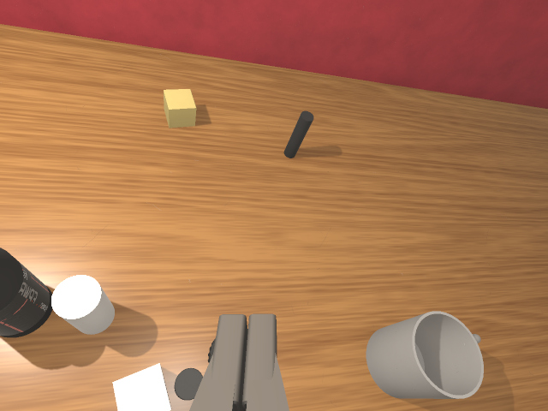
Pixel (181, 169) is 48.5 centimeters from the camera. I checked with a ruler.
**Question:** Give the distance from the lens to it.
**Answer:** 48.5 centimeters.

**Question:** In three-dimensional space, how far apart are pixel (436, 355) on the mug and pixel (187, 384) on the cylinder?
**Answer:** 30.2 centimeters.

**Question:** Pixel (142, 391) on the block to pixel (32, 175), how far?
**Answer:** 30.9 centimeters.

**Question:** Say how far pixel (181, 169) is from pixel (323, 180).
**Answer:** 22.9 centimeters.

